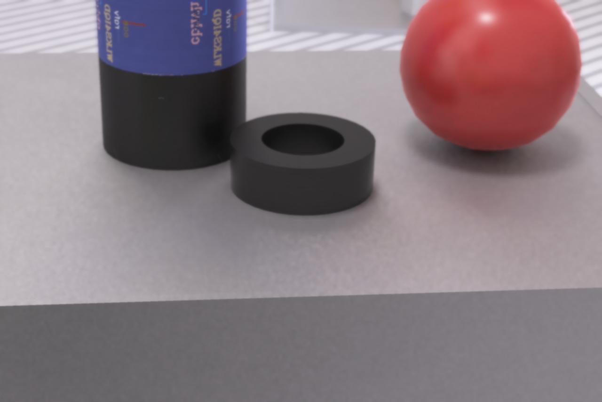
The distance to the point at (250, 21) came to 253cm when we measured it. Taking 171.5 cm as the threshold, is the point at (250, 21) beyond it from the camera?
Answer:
yep
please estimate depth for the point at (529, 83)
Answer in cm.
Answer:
45.2
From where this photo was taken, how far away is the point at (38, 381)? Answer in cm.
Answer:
38
